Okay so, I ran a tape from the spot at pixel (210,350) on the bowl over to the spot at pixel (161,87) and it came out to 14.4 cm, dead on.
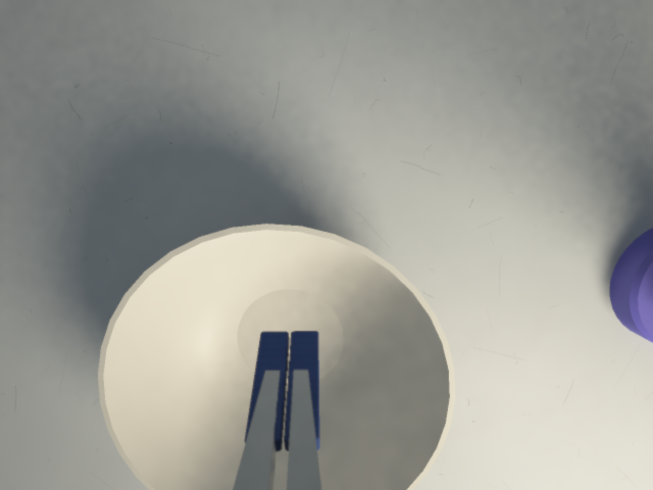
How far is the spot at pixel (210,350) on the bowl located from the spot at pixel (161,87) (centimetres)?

14.4 centimetres

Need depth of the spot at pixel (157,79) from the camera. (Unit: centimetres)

17.8 centimetres

